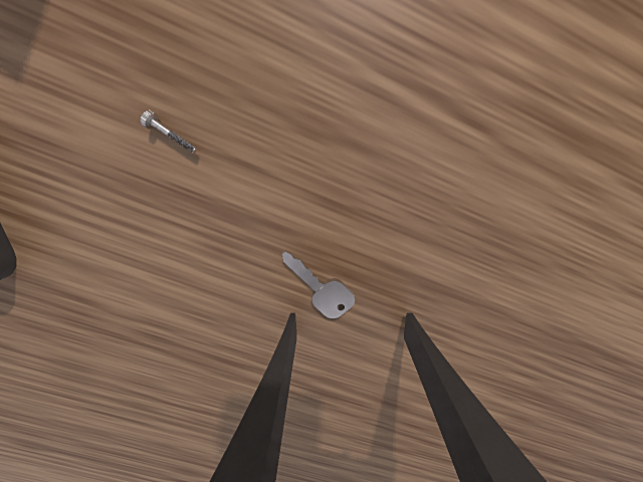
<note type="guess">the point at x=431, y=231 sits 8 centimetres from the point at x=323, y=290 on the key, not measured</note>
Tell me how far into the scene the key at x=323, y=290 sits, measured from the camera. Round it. 12 centimetres
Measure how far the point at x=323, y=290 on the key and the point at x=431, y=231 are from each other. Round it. 6 centimetres
